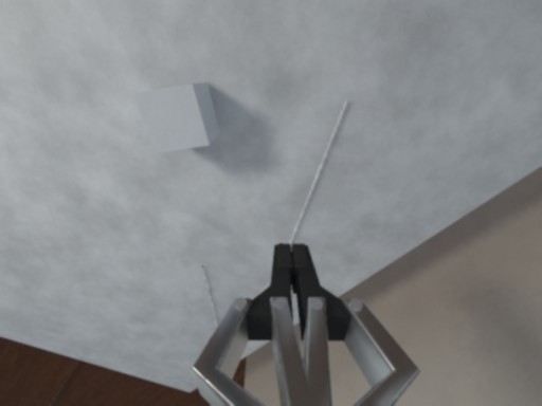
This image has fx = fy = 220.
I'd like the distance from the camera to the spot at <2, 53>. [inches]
7.5
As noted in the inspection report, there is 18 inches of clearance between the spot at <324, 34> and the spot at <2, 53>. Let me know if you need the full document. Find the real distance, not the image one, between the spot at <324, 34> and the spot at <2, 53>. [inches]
18
